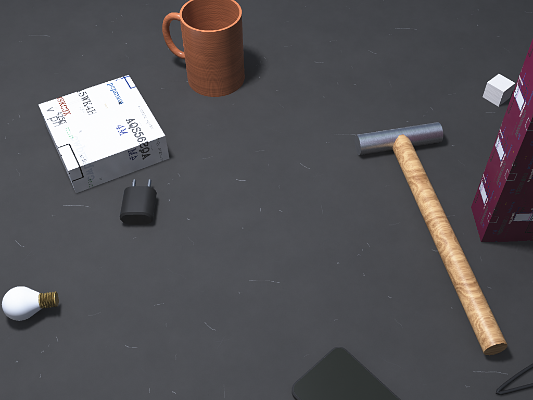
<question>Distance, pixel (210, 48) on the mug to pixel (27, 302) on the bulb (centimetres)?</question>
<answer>Roughly 39.3 cm</answer>
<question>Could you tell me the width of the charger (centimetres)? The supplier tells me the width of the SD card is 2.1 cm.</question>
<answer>Roughly 3.9 cm</answer>
